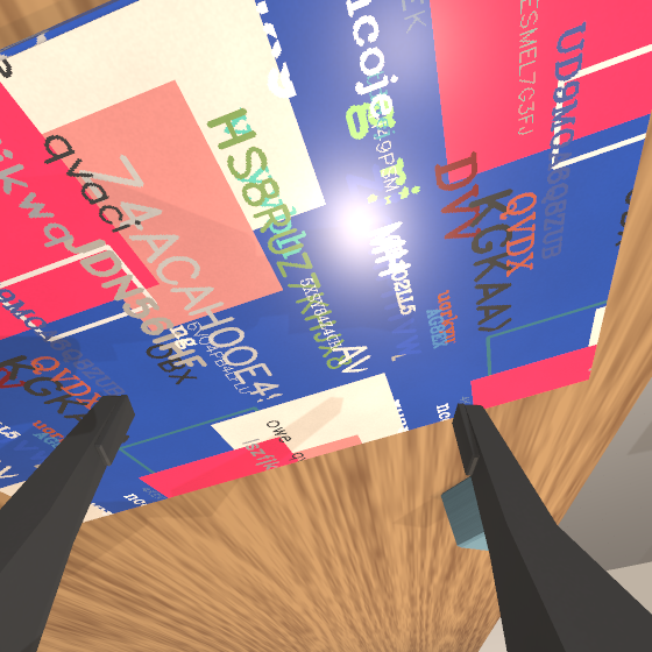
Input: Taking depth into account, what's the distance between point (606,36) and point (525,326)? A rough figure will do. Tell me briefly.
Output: approx 9 cm
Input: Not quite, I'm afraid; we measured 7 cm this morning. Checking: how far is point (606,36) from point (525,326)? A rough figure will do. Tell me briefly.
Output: From what you told me, 7 cm.
